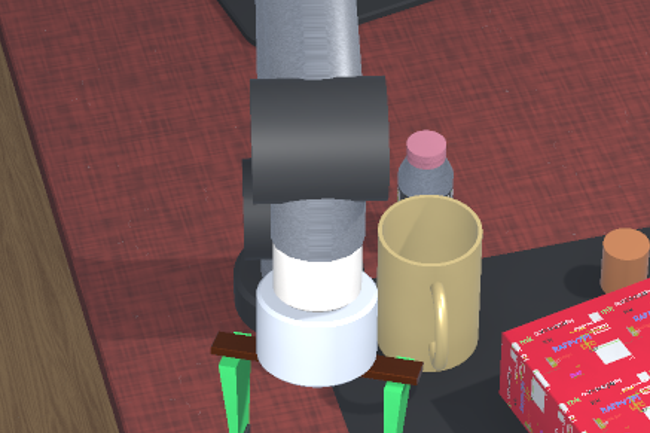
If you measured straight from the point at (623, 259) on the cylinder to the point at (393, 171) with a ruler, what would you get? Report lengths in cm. About 23 centimetres.
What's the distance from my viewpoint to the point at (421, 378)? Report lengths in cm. About 251 centimetres.
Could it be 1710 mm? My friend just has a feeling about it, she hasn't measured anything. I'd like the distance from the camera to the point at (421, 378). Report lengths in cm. About 251 centimetres.
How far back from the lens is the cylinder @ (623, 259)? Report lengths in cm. About 255 centimetres.
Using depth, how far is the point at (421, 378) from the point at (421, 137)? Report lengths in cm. About 19 centimetres.
